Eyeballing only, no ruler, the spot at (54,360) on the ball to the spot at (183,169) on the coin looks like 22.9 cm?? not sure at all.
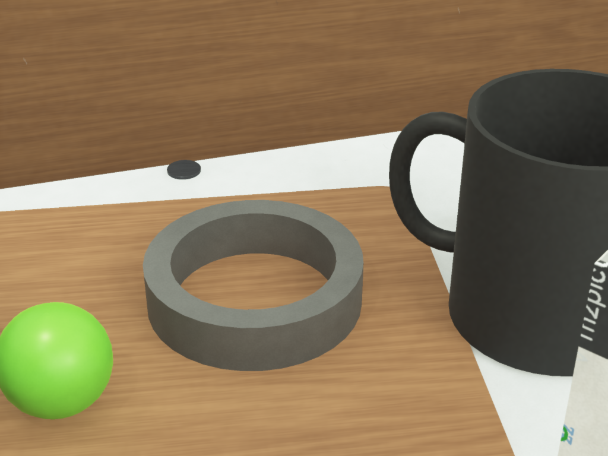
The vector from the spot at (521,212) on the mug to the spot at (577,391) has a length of 16 cm.
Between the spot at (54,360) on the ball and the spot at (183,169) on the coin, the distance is 21.4 cm.
